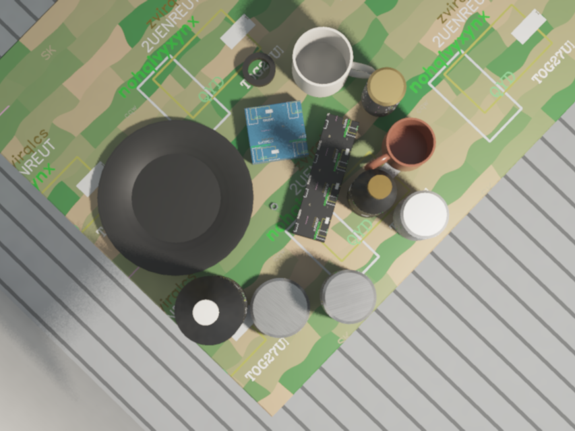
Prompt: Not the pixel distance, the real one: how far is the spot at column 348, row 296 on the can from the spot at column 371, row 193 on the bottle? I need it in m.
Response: 0.18 m

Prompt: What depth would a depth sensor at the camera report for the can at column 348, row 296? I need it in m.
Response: 1.77 m

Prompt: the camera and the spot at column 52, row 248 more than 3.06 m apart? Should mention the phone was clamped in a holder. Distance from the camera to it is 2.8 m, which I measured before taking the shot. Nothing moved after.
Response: no

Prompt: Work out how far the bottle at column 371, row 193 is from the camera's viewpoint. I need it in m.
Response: 1.66 m

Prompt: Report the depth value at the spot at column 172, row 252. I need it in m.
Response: 1.88 m

